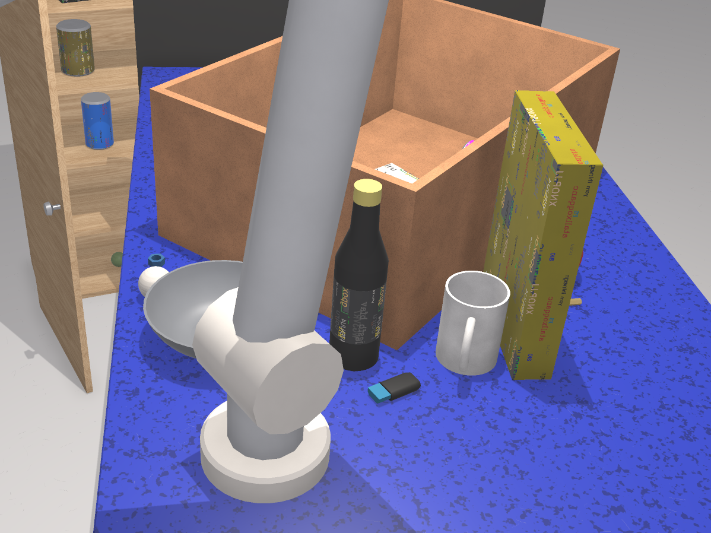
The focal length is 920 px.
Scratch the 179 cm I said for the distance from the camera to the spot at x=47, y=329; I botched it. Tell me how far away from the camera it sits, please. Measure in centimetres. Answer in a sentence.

The spot at x=47, y=329 sits 221.7 cm from the camera.

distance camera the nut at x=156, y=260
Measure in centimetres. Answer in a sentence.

The depth at the nut at x=156, y=260 is 124.1 cm.

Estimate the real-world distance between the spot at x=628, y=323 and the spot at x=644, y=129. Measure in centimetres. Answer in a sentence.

The direct distance between the spot at x=628, y=323 and the spot at x=644, y=129 works out to 241.3 cm.

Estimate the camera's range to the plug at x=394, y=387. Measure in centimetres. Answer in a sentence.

Along the camera's viewing axis, the plug at x=394, y=387 is 104.2 cm out.

